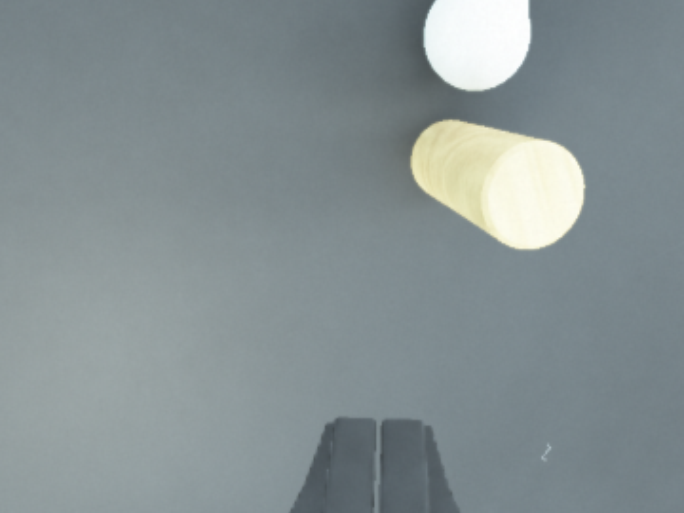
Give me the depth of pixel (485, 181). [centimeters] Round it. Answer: Roughly 15 cm
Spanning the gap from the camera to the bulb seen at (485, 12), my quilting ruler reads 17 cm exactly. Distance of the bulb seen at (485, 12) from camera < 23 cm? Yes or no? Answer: Yes
